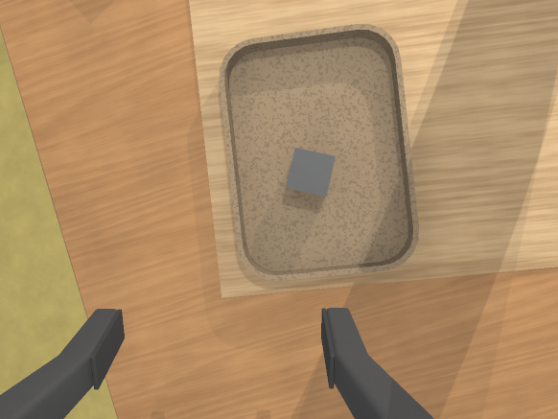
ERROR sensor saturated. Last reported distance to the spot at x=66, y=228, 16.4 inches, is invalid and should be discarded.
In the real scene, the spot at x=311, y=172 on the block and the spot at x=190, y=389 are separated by 8.8 inches, point to point.
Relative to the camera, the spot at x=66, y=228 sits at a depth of 18 inches.
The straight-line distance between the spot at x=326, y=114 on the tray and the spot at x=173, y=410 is 11.6 inches.
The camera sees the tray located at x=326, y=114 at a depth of 17 inches.
